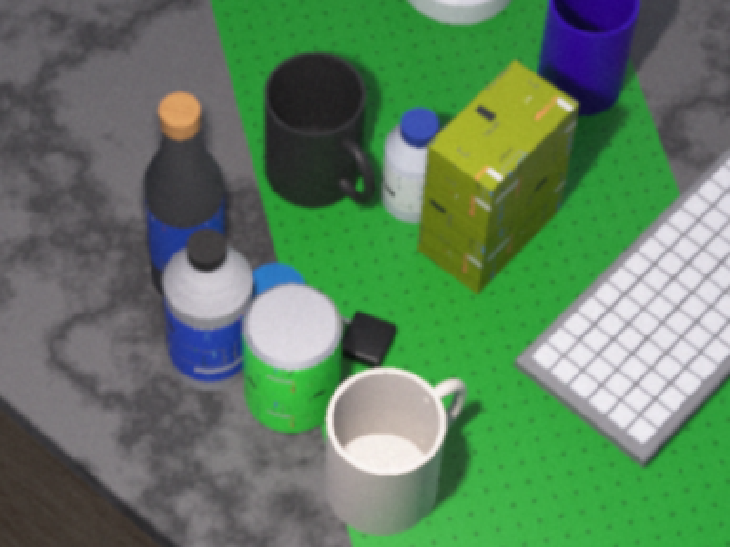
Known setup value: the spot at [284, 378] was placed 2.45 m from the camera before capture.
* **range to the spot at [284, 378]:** 2.45 m
